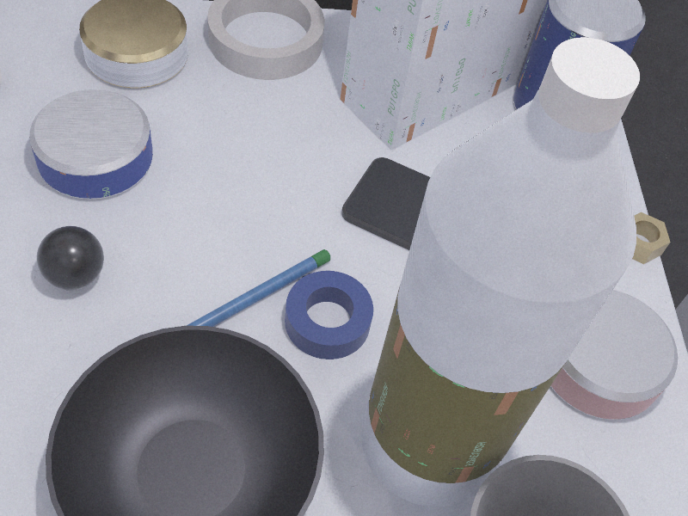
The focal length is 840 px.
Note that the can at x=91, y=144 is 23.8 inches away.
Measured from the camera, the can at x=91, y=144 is 23.8 inches away.
